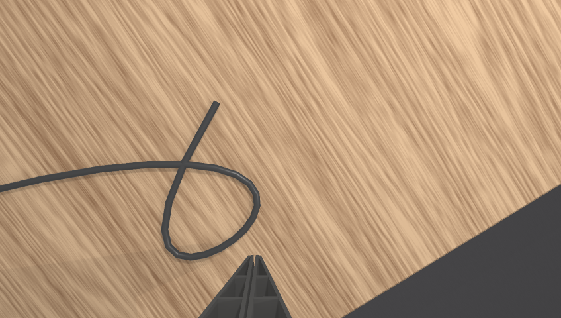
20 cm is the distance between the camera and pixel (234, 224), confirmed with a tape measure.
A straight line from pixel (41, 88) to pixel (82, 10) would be 5 cm long.
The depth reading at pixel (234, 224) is 20 cm.
